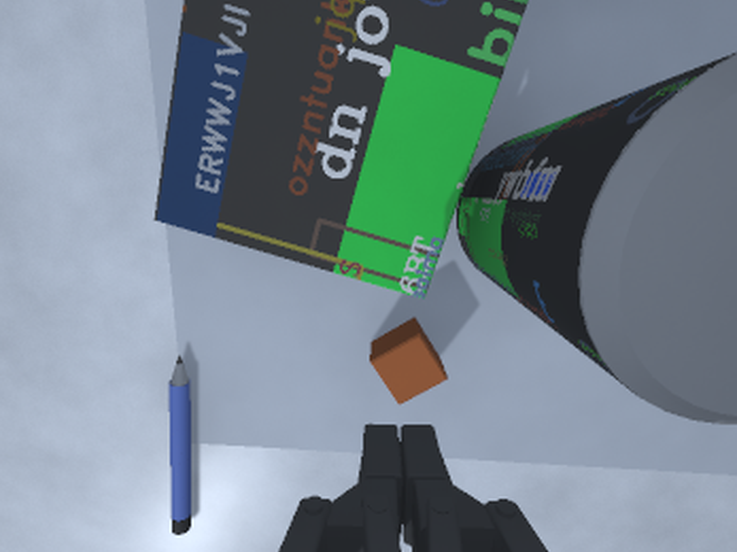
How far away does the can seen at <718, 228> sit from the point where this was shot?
6.3 centimeters
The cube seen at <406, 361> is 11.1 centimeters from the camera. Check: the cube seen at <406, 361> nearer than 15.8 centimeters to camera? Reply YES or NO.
YES
